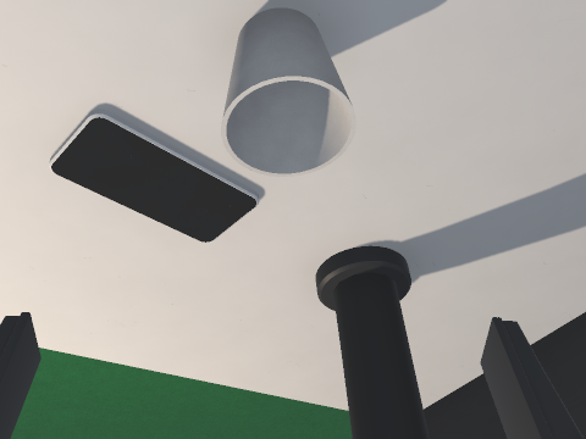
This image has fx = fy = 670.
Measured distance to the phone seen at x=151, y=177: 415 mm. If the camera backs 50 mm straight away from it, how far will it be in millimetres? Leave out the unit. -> 465
